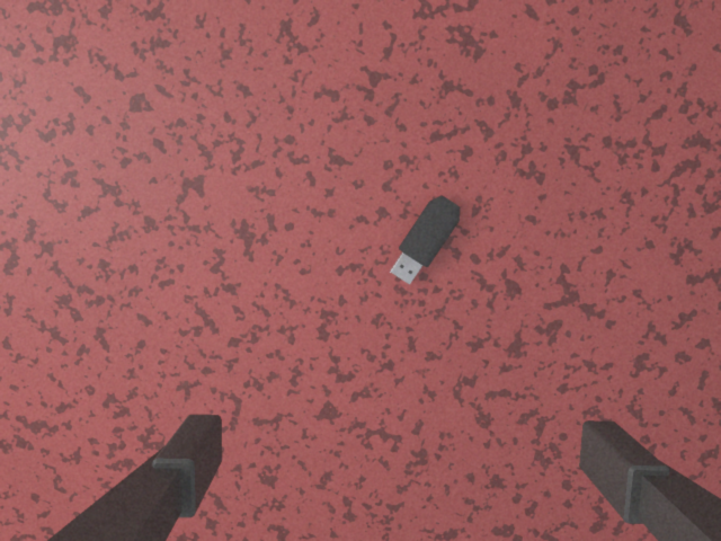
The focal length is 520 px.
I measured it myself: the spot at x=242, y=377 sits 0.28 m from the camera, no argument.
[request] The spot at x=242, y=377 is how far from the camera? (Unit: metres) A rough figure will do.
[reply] 0.28 m, going by the figure you gave.
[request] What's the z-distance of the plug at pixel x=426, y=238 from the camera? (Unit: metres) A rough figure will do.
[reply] That's 0.26 m.
